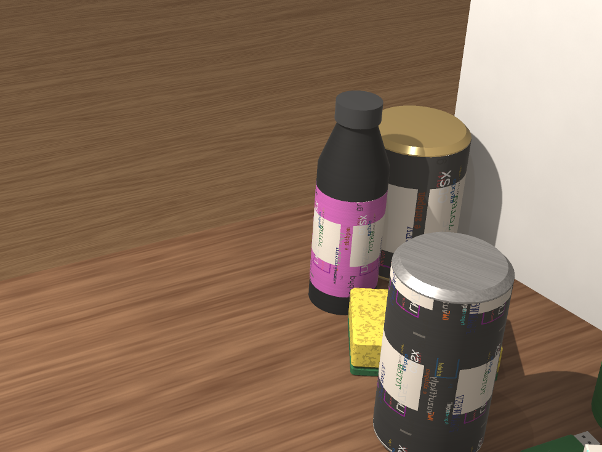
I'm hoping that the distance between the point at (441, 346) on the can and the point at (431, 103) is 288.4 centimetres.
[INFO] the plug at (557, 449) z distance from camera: 61.2 centimetres.
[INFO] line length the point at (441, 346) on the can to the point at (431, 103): 218.4 centimetres.
